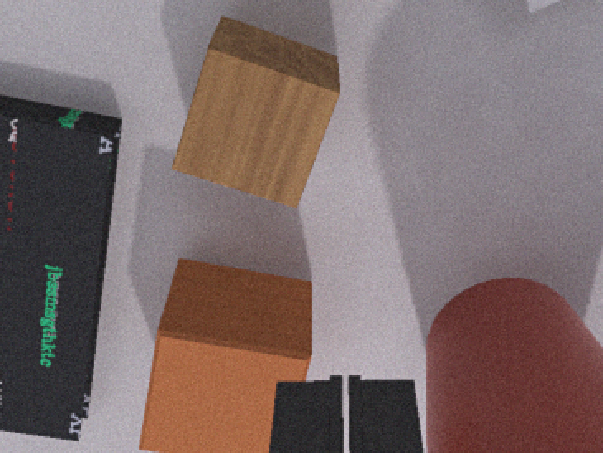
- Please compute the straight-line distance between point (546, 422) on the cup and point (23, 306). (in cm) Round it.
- About 17 cm.
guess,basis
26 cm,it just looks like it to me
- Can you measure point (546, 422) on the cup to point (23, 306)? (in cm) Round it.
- About 17 cm.
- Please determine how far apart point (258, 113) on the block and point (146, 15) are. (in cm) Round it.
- About 5 cm.
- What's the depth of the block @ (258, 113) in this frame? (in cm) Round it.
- About 22 cm.
